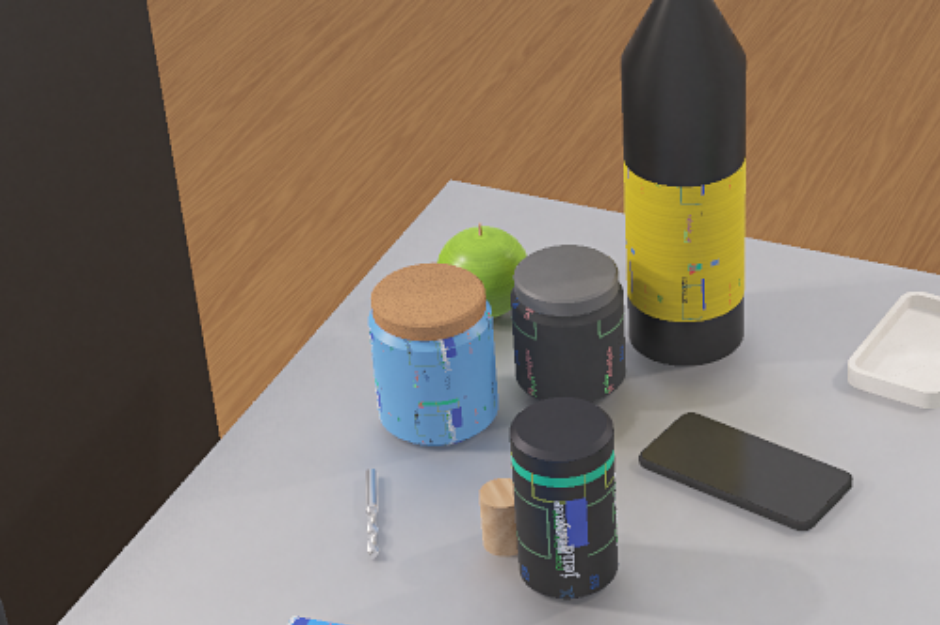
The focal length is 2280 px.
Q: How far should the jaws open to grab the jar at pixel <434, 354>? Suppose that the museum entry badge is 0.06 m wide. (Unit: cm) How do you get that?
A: Depth ~ 159.4 cm
Edges: (374, 361), (492, 347)
Apparent size = sqrt((492 - 374)**2 + (361 - 347)**2) = 119 px
Physical size = depth * apparent size / focal length = 159.4 * 119 / 2280 = 8.3 cm
